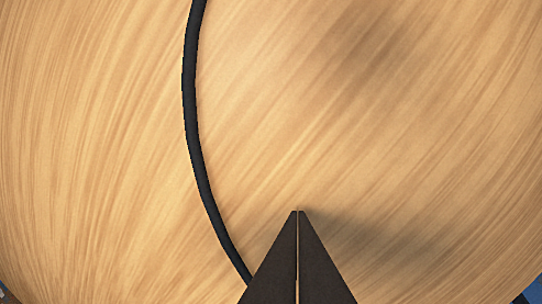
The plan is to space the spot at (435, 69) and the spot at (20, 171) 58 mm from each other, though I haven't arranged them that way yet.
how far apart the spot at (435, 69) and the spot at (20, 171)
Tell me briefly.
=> Roughly 300 mm in a straight line.
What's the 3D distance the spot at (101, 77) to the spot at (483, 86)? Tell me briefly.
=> Approximately 191 mm.
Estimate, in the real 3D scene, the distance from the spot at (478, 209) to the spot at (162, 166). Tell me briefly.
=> About 182 mm, straight-line.
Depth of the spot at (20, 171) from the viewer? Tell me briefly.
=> Looks like 142 mm.
